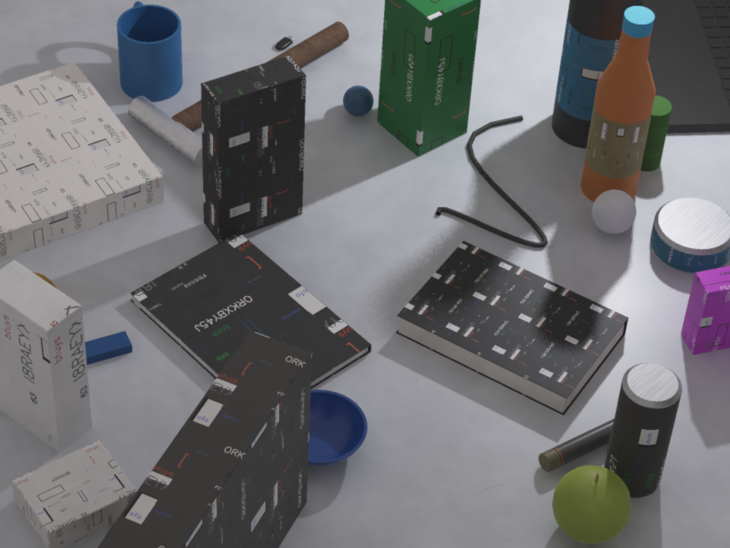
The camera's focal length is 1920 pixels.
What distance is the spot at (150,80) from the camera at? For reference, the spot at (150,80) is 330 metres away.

It looks closer to 2.11 metres, so I'd double-check that 330 metres.

